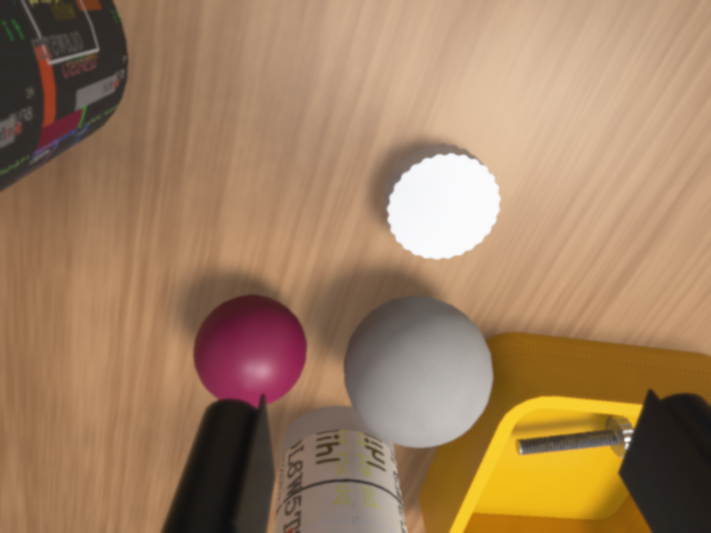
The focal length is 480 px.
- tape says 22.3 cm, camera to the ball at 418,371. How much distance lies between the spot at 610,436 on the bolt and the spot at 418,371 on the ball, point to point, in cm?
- approximately 19.2 cm
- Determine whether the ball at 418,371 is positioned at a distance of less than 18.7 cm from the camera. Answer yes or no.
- no
